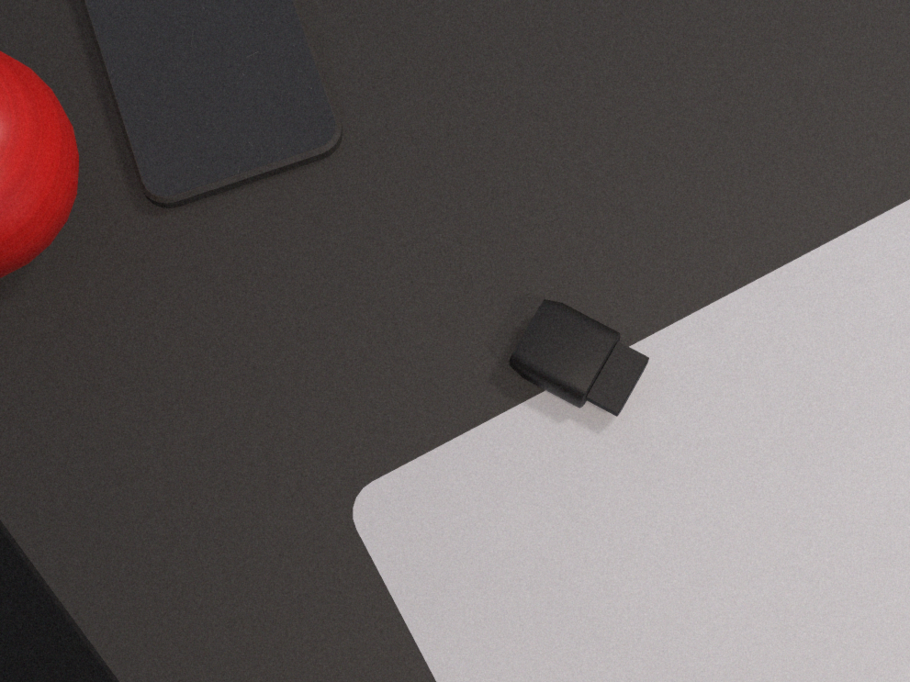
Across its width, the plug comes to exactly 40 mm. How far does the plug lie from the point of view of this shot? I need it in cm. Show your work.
True size = 4.0 cm (given)
Endpoints: (559, 396), (599, 322)
Apparent size = sqrt((599 - 559)**2 + (396 - 322)**2) = 84 px
Focal length ~ 1600 px
Depth = focal length * true size / apparent size = 1600 * 4.0 / 84 = 76.2 cm
